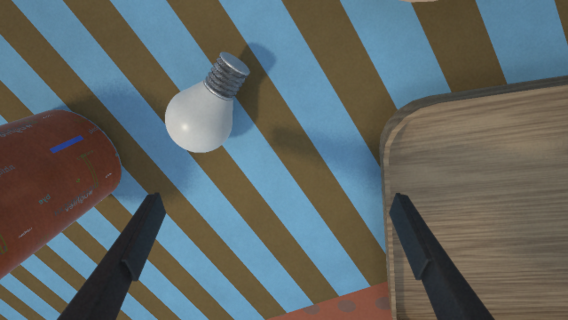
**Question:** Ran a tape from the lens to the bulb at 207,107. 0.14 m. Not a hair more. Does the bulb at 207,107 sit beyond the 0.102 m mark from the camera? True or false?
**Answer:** True

